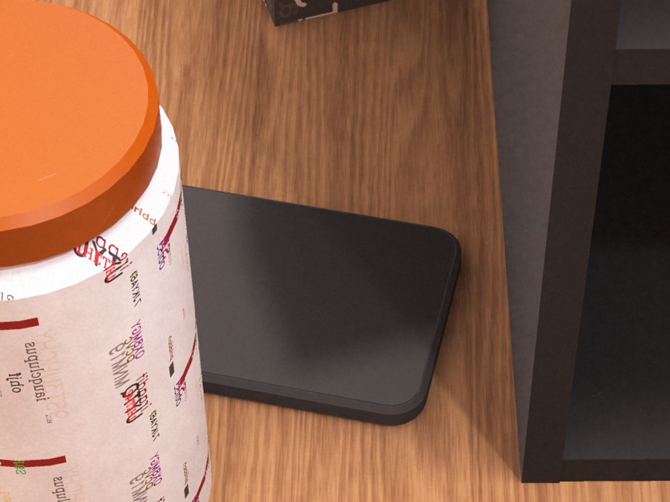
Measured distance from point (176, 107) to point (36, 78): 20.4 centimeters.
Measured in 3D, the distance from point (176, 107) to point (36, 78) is 20.4 centimeters.
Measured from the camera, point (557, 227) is 45.3 centimeters away.
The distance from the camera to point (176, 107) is 62.7 centimeters.
